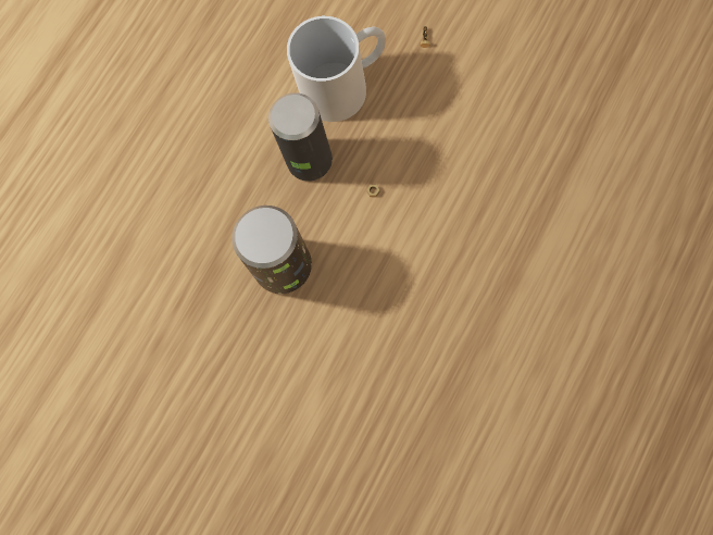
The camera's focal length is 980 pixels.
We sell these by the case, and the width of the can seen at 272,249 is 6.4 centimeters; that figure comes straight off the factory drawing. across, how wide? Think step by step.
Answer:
True span = 6.4 cm (your figure)
There's nothing to calculate: the width is 6.4 cm.
